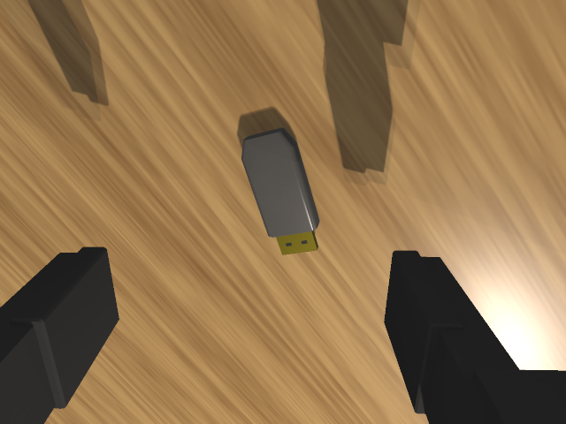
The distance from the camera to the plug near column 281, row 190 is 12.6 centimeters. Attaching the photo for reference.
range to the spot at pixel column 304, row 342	16.1 centimeters.
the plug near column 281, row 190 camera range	12.6 centimeters.
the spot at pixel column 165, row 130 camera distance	13.5 centimeters.
